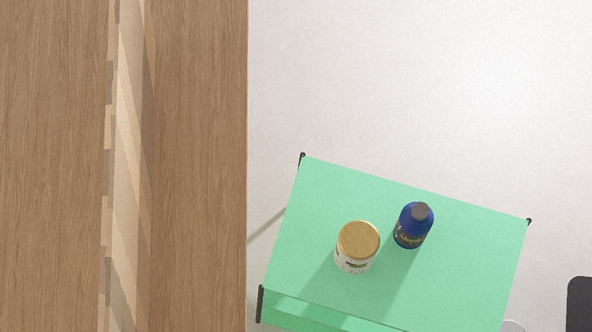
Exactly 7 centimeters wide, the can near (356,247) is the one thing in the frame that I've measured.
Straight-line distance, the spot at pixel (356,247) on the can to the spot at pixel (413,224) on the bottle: 11 centimeters.
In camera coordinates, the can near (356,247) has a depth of 225 centimeters.
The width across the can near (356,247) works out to 7 centimeters.
